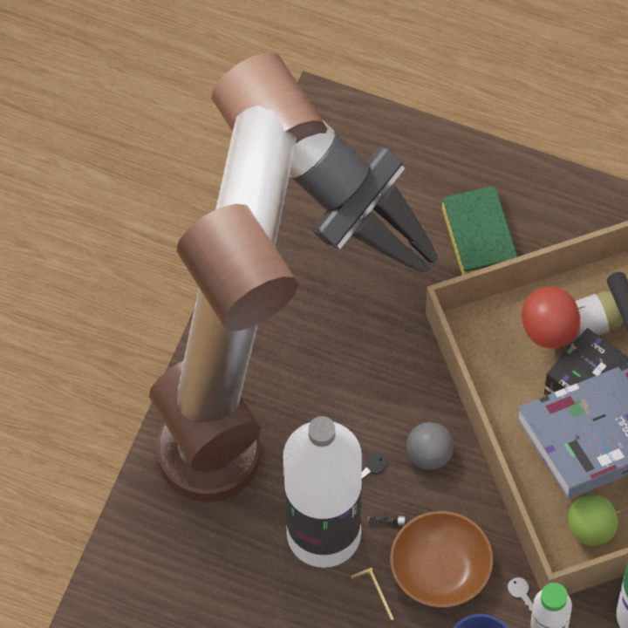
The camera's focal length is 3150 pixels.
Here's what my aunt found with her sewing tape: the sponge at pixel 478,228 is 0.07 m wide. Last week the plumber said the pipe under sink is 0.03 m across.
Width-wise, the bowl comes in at 0.12 m.
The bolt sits 3.71 m from the camera.
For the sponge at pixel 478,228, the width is 0.07 m.
